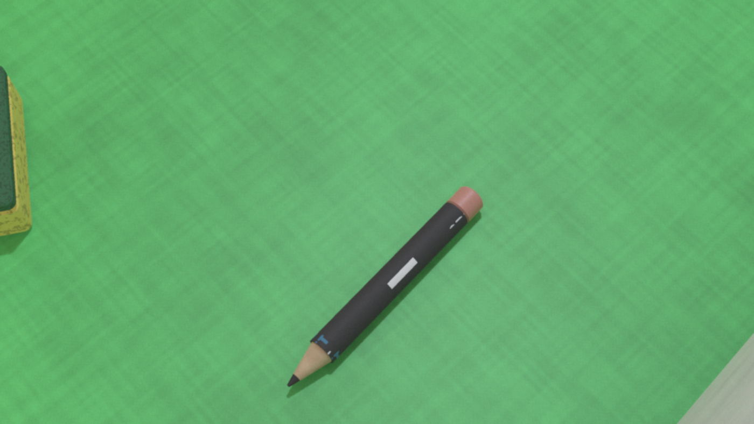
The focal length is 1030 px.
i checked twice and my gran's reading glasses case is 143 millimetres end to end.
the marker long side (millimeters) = 108
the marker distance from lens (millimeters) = 398
